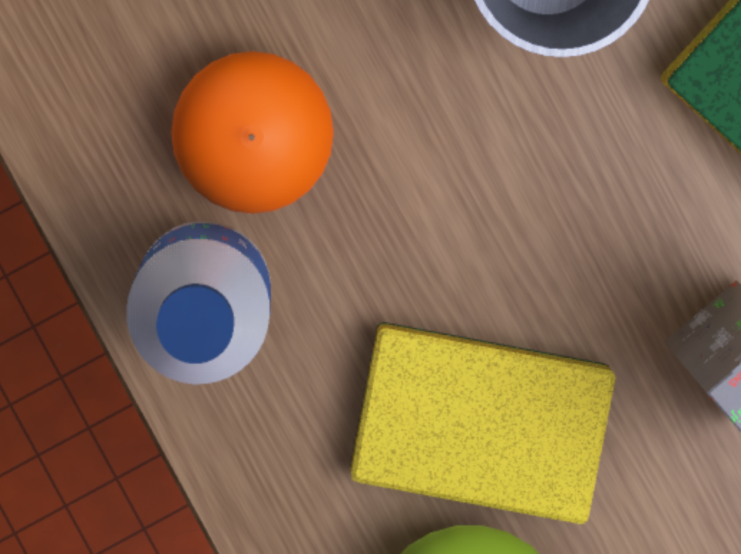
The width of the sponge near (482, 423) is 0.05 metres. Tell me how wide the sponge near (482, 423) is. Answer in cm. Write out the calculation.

Actual span ~ 5.0 cm, as given
There's nothing to calculate: the width is 5.0 cm.
